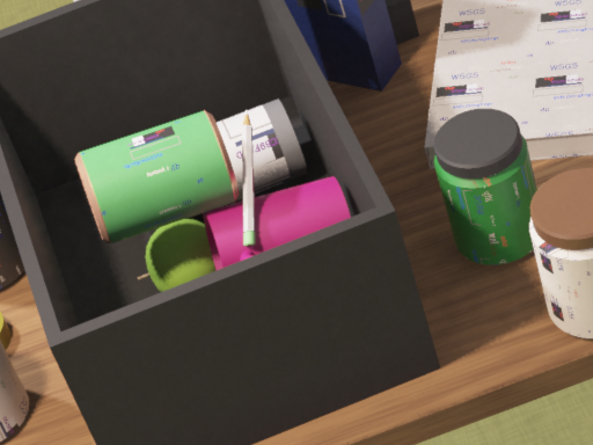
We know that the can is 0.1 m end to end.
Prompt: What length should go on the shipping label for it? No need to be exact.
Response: 0.1 m, going by the figure you gave.

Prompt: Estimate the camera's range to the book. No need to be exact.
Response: Depth: 1.7 m.

